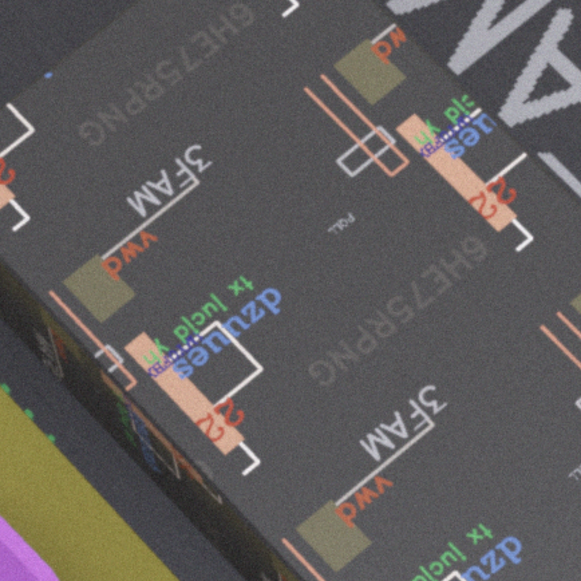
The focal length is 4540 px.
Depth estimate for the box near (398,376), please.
82.8 centimeters
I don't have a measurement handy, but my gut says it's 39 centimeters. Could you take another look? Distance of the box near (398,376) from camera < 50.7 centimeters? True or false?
False
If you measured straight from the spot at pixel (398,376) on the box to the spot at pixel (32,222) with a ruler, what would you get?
7.6 centimeters
